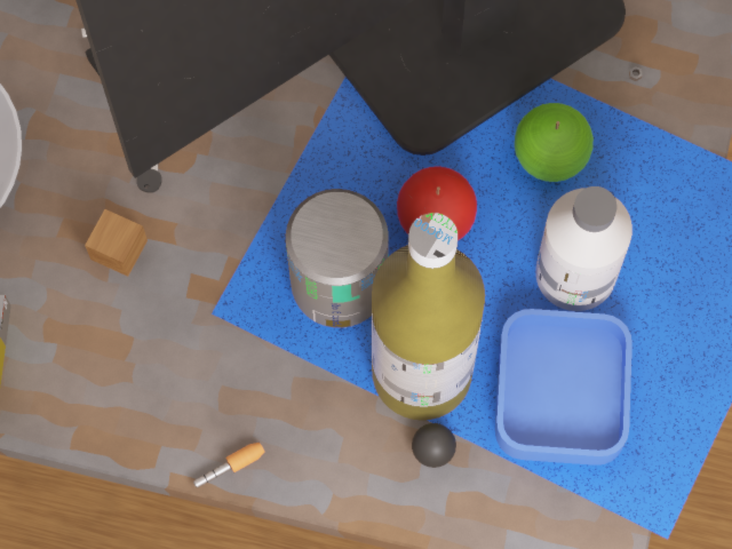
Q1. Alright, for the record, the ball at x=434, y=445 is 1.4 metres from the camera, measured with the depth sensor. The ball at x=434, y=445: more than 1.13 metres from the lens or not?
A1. Yes

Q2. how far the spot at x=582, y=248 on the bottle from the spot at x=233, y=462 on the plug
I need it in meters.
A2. 0.29 metres

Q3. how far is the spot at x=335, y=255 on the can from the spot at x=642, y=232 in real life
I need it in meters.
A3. 0.26 metres

